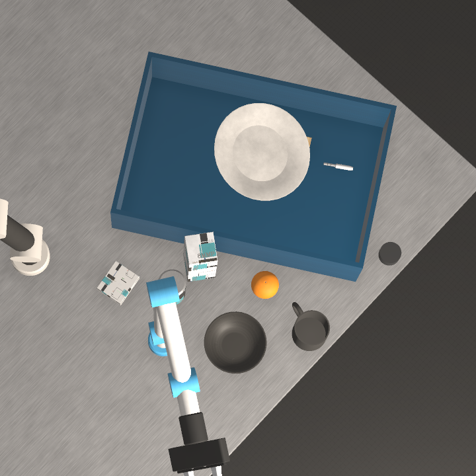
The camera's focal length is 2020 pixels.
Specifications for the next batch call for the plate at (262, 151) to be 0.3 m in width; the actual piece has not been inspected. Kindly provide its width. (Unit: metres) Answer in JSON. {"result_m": 0.24}
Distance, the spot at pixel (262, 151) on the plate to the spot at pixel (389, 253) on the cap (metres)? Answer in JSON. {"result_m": 0.39}
